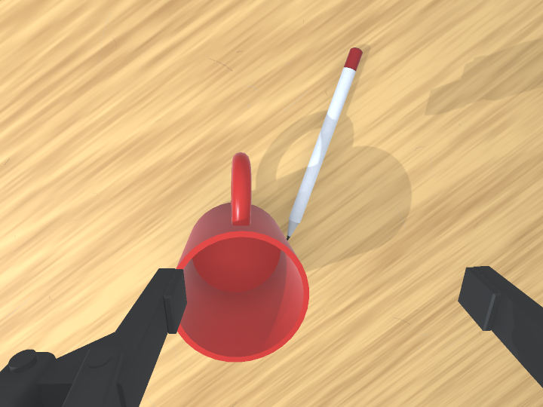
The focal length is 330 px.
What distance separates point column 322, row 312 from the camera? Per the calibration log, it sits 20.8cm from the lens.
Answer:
20.8cm.
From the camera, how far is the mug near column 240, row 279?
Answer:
About 19.4cm.
